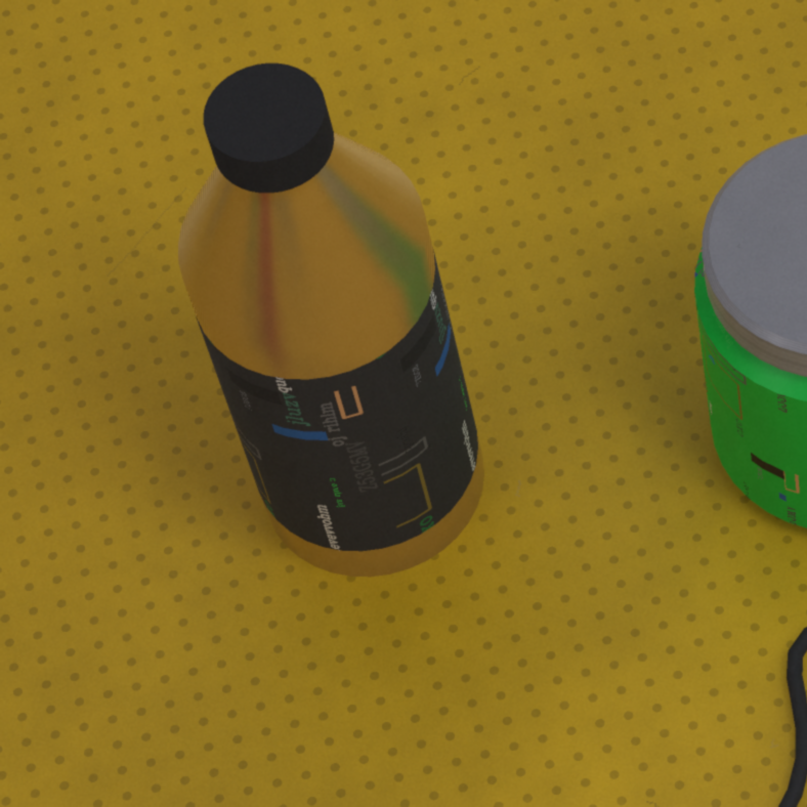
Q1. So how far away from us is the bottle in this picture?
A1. About 812 millimeters.

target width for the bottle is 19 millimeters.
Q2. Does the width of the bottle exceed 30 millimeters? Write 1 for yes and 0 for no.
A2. 1

